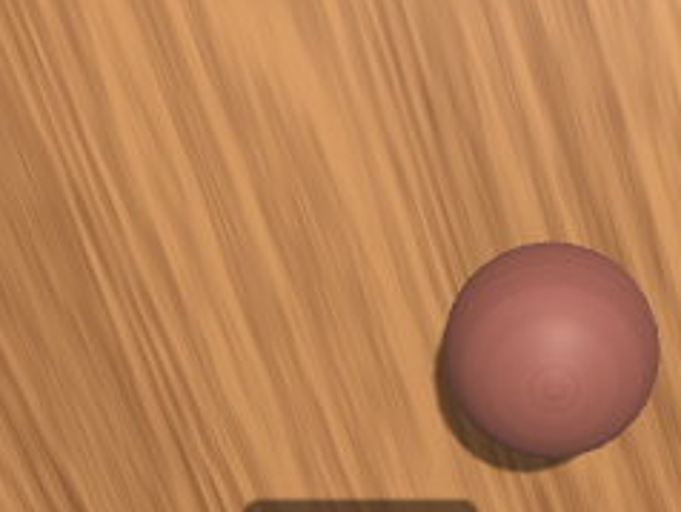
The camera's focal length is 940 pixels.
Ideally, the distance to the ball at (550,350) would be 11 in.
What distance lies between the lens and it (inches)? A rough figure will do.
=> approximately 8 in
